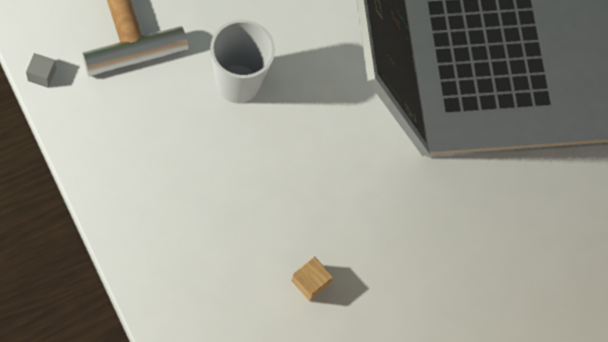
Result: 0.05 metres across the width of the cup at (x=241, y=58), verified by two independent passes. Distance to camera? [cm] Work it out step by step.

True size ≈ 5.0 cm (given)
Endpoints: (212, 61), (271, 61)
Size in the image = 271 - 212 = 59 px
Focal length ≈ 1370 px
Distance = focal length * true size / size in the image = 1370 * 5.0 / 59 = 116.1 cm
